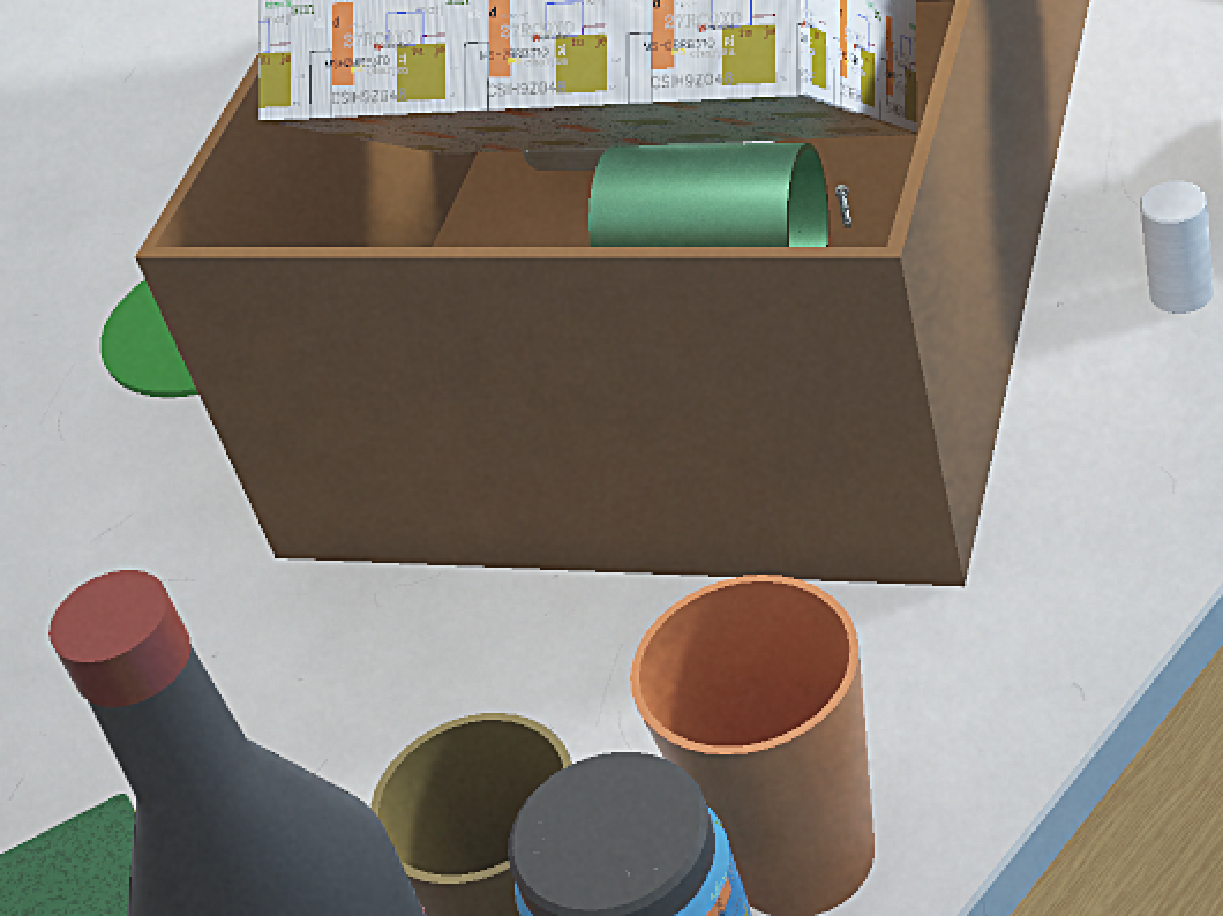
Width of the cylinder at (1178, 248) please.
26 millimetres.
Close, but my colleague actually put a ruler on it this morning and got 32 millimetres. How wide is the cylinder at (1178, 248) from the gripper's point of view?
32 millimetres.
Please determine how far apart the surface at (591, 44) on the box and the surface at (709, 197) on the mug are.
182 millimetres.
